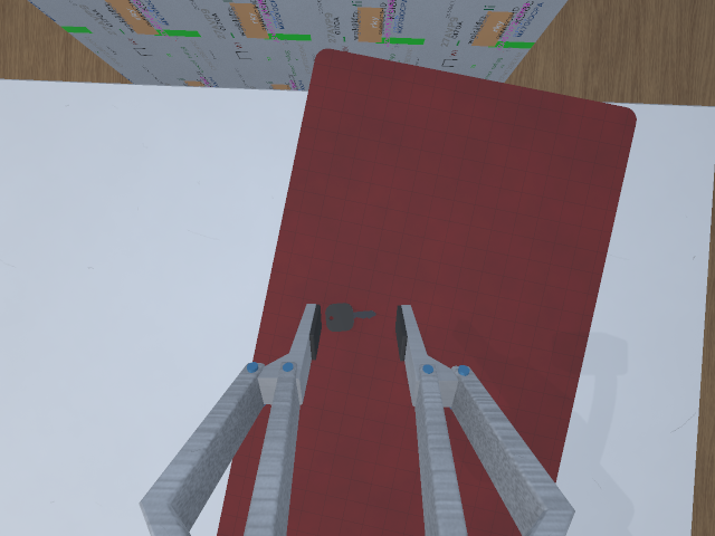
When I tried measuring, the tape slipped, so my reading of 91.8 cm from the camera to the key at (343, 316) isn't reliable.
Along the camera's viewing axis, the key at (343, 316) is 26 cm out.
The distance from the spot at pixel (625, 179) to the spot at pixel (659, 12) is 158.6 cm.
